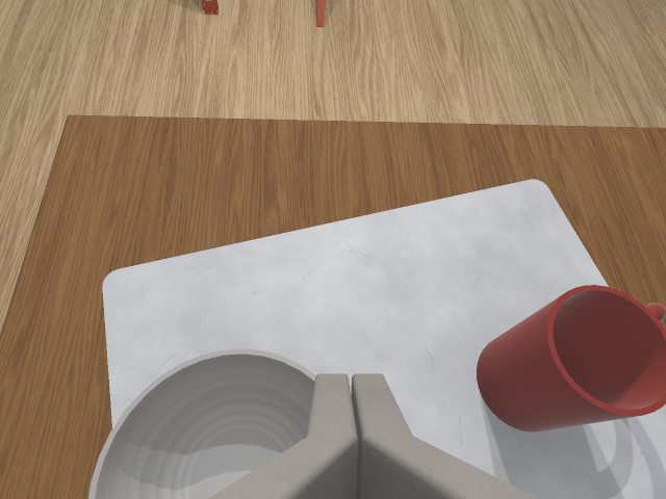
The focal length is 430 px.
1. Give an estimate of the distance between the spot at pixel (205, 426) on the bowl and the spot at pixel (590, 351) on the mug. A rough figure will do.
0.25 metres
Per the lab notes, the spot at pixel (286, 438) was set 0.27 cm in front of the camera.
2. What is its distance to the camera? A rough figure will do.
Roughly 0.27 metres. The 0.27 cm figure must have the wrong number or unit.
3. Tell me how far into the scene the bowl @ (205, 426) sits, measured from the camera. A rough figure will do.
0.27 metres
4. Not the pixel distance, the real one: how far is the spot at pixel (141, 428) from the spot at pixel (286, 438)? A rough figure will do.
0.08 metres
